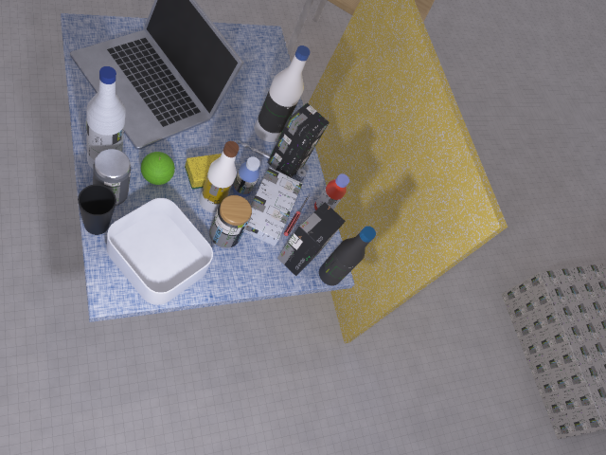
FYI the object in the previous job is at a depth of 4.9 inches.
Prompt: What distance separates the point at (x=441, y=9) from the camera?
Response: That's 119.2 inches.

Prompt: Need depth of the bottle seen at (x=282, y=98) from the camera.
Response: Estimated at 53.9 inches.

